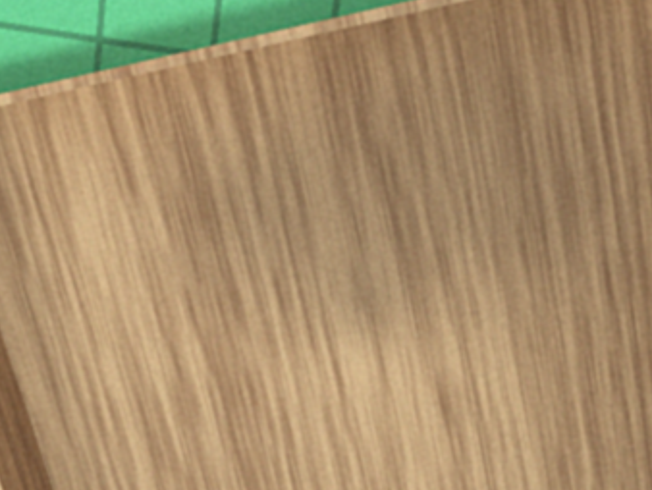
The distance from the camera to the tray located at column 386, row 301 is 252 millimeters.
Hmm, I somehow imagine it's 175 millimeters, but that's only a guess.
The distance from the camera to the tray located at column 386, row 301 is 252 millimeters.
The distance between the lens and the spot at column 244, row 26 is 235 millimeters.
